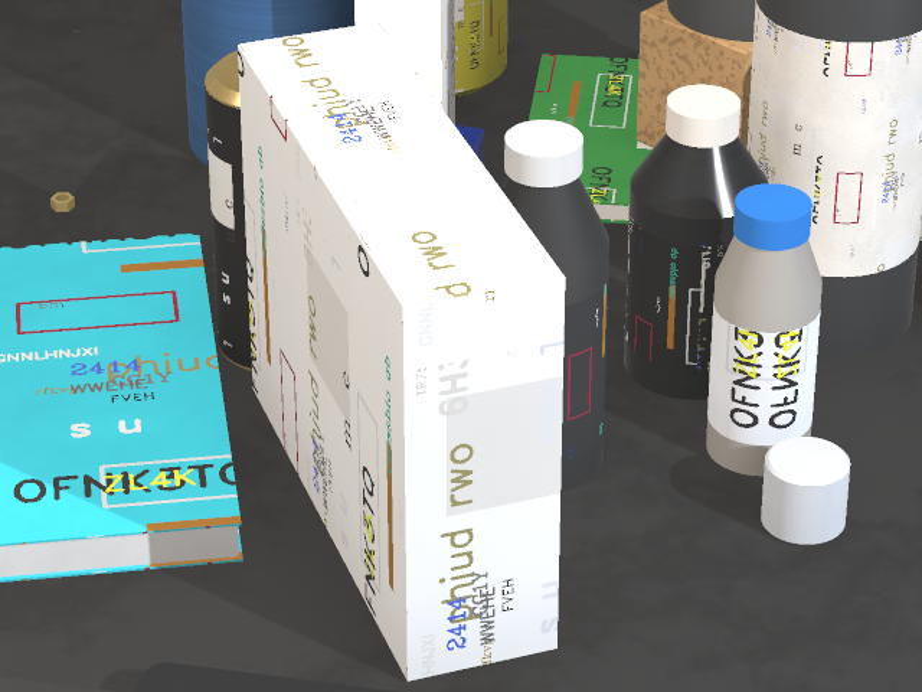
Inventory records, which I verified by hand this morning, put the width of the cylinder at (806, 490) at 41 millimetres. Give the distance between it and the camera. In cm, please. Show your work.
Physical span ≈ 4.1 cm (as stated)
Opposite edges: (764, 488), (847, 493)
Span in pixels = √((847 − 764)² + (493 − 488)²) = 83 px
Focal length ≈ 2990 px
Distance from the camera = focal length × physical span ÷ span in pixels = 2990 × 4.1 ÷ 83 = 147.7 cm
